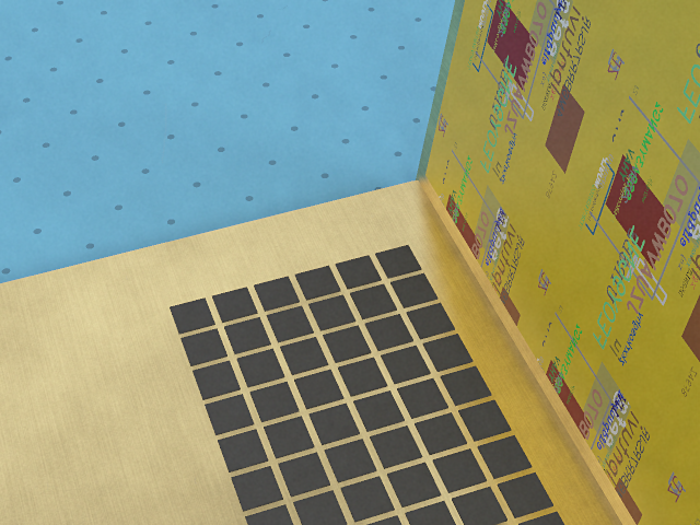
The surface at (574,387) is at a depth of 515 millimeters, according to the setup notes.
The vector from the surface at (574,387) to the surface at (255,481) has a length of 129 millimeters.
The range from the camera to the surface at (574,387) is 515 millimeters.
